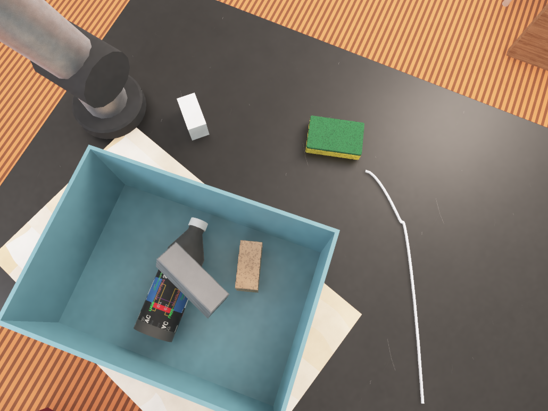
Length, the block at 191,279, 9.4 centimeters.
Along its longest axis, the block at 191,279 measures 9.4 centimeters.
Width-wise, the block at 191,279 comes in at 3.7 centimeters.
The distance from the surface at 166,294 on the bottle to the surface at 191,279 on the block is 5.2 centimeters.
